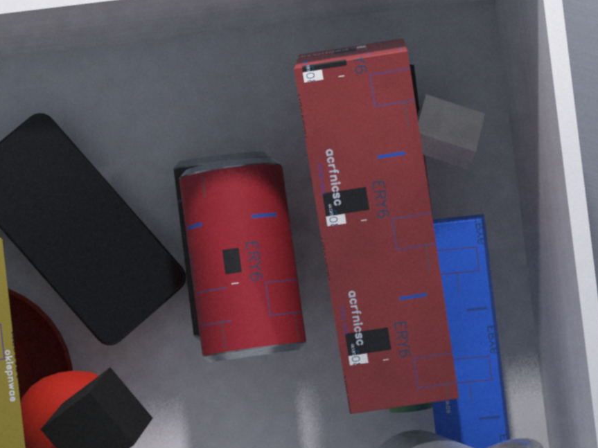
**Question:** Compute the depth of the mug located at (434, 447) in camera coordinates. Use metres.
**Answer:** 1.004 m

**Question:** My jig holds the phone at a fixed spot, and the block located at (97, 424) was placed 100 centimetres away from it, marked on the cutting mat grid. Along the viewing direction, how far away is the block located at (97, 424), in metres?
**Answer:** 1 m

